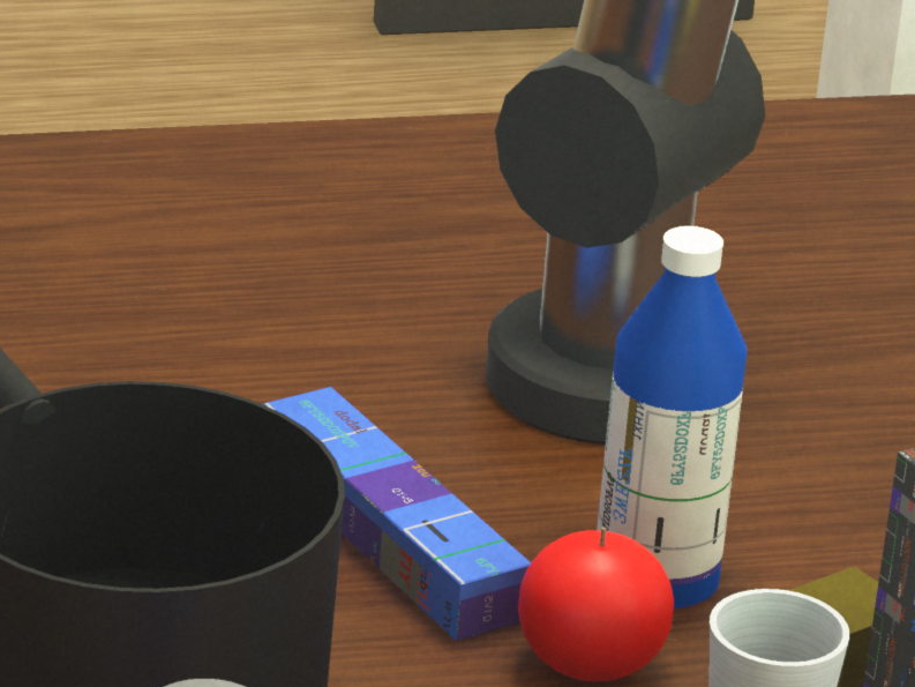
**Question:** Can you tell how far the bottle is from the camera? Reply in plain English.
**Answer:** The camera is 6.1 ft from the bottle.

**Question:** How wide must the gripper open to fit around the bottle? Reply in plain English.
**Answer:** Just about 0.2 ft.

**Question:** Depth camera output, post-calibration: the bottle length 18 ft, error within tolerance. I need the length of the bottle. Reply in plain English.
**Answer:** It looks closer to 0.6 ft, so I'd double-check that 18 ft.

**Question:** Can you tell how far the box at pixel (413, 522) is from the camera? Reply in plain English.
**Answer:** Close to 6.3 ft.

